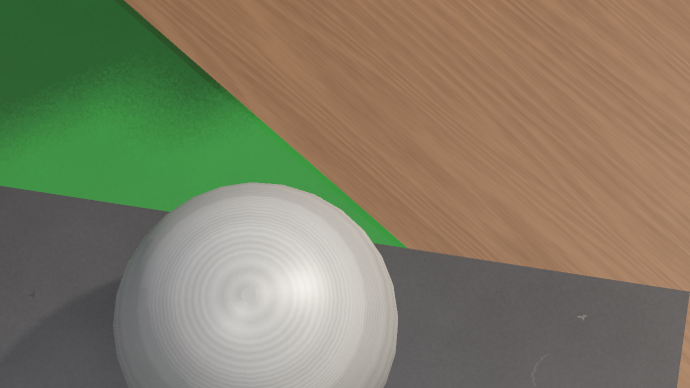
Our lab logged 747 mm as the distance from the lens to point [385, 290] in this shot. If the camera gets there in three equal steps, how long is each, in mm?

249 mm

